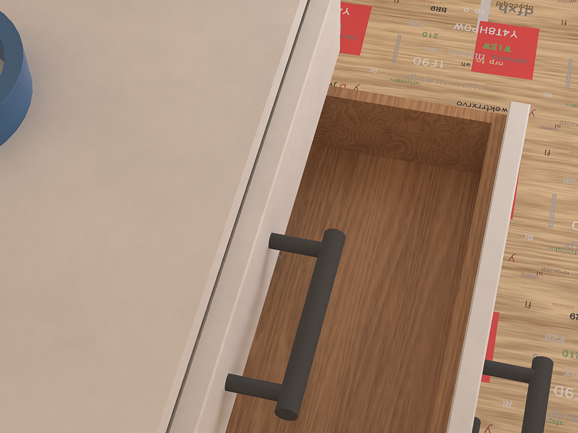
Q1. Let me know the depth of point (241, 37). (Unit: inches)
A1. Approximately 25.9 inches.

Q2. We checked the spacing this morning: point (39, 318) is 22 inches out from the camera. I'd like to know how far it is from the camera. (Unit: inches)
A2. Based on your figure, 22 inches.

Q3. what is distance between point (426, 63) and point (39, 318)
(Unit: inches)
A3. Straight line: 27.5 inches.

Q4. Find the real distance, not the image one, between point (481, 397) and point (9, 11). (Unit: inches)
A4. Straight line: 19.5 inches.

